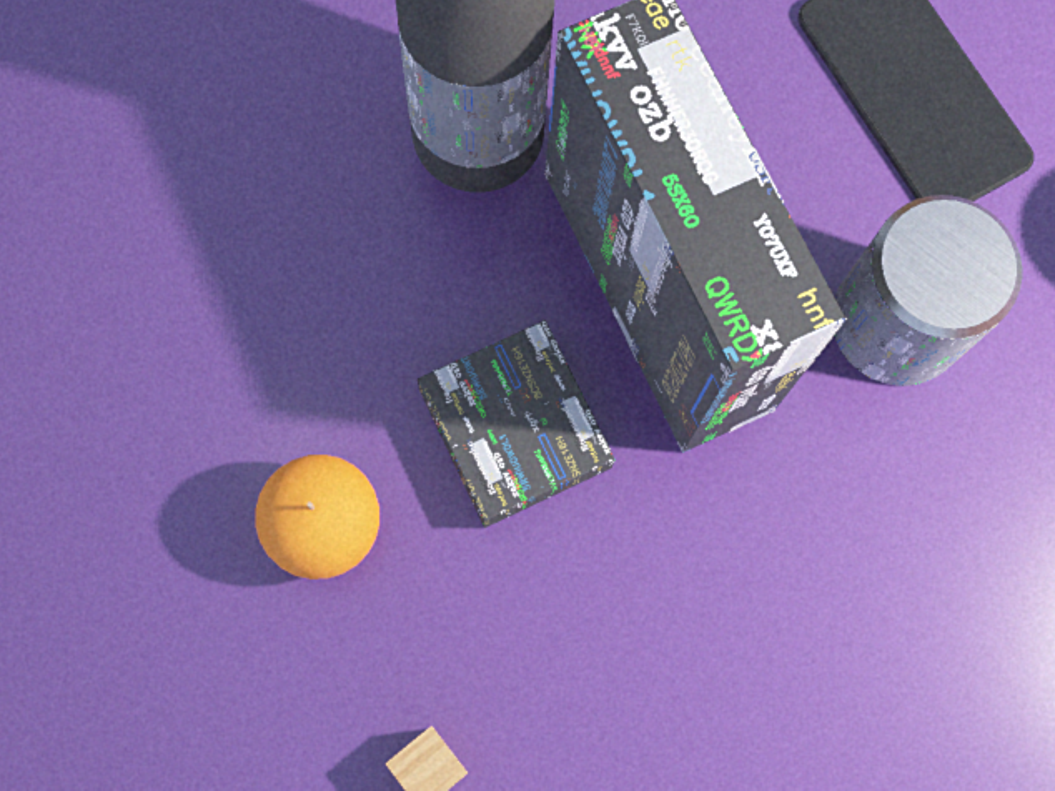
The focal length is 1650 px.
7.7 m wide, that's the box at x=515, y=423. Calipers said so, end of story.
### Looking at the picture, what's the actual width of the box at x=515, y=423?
That 7.7 m doesn't fit this picture. I'd estimate 7.7 cm.

